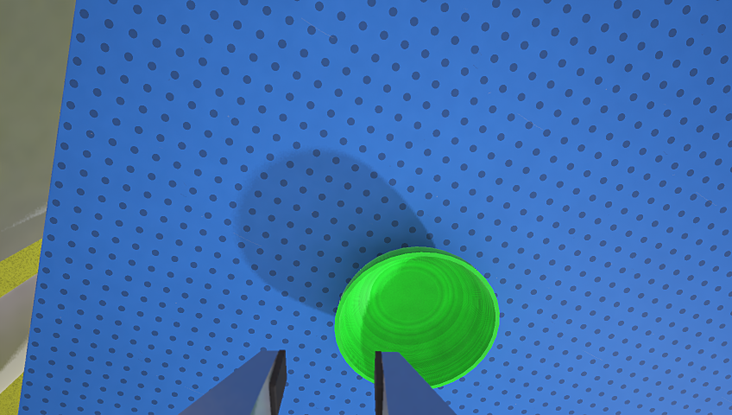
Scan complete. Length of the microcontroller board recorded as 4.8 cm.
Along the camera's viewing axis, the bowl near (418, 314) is 32 cm out.
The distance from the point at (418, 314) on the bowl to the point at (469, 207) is 10 cm.
